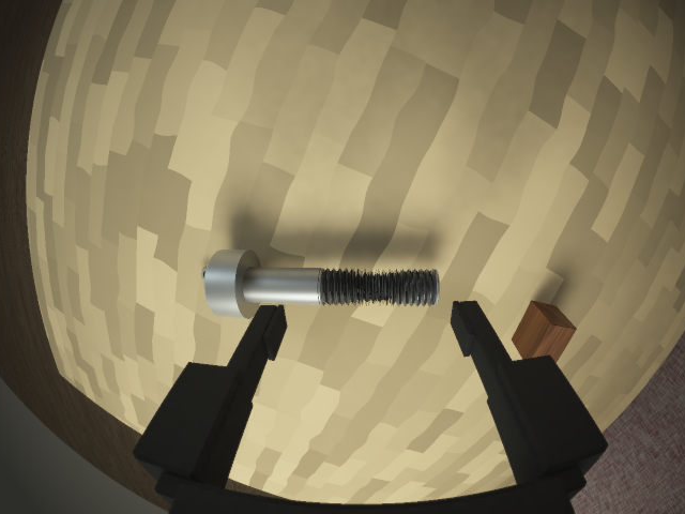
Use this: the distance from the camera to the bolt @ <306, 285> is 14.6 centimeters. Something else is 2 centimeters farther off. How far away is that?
That comes to 16.6 centimeters.

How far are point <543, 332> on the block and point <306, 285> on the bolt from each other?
I get 13.7 centimeters.

